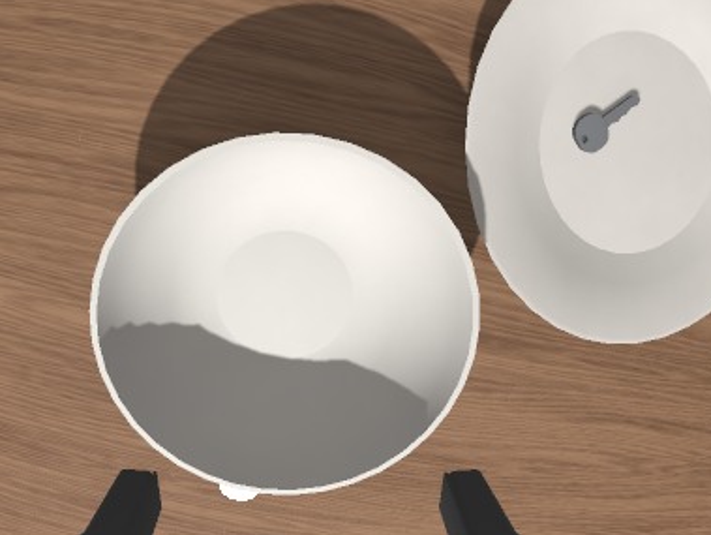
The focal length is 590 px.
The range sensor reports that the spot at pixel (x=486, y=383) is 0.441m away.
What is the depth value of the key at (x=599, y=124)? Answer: The camera is 0.38m from the key at (x=599, y=124).
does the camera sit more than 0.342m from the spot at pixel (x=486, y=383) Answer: Yes.
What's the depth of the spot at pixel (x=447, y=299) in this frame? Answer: That's 0.365m.
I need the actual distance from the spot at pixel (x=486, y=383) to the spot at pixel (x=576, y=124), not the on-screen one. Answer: It comes to 0.202m.
